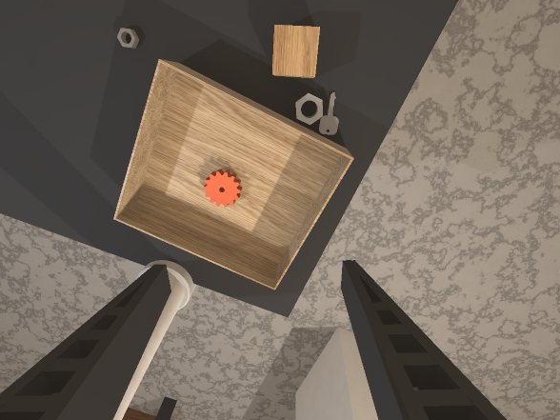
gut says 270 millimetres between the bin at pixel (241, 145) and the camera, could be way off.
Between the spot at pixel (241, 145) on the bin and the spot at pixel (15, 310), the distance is 2048 millimetres.
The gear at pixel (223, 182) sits 403 millimetres from the camera.
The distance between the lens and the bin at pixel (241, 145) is 398 millimetres.
